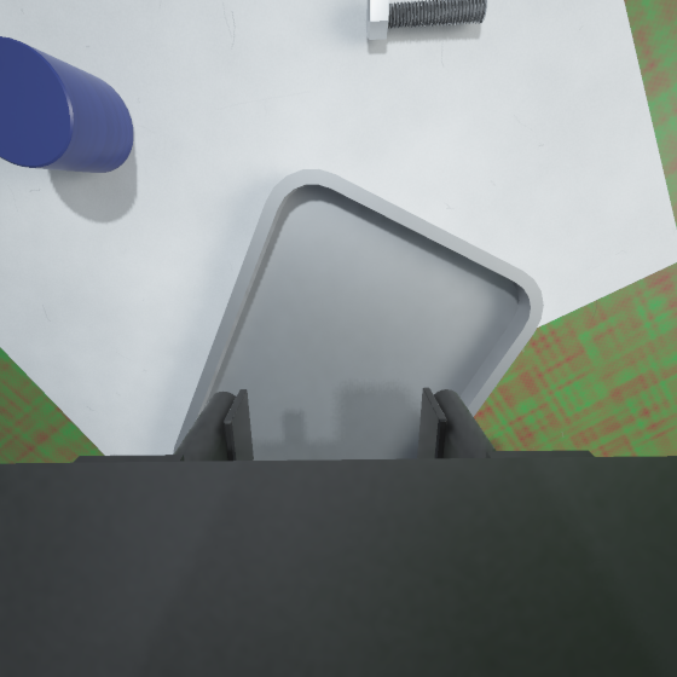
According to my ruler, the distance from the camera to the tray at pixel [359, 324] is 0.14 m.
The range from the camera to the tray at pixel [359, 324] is 0.14 m.
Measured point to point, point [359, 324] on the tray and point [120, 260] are 0.091 m apart.
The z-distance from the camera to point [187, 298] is 0.14 m.
